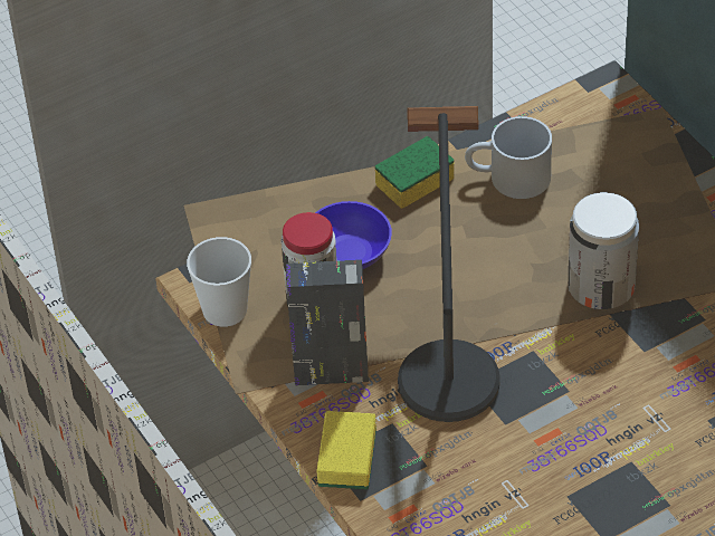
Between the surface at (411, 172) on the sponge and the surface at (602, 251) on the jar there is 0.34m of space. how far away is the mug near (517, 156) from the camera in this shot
approximately 3.53m
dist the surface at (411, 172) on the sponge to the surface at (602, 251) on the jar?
0.34m
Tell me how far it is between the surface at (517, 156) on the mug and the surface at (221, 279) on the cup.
approximately 0.46m
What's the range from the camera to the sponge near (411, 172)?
approximately 3.47m
